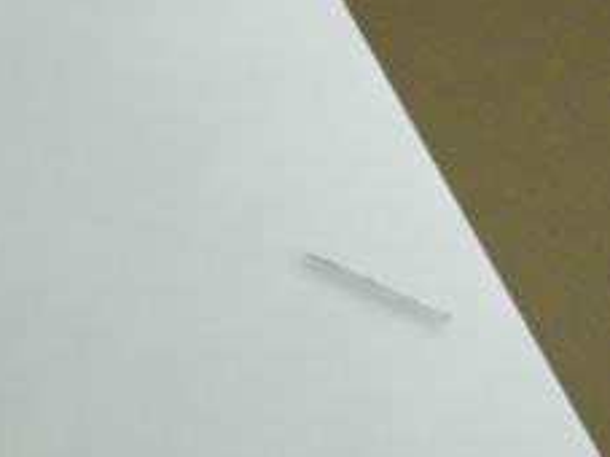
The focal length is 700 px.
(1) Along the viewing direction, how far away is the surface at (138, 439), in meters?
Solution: 0.328
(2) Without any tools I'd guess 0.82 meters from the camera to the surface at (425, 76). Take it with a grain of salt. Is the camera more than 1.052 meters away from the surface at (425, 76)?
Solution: yes
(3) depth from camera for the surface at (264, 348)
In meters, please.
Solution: 0.341
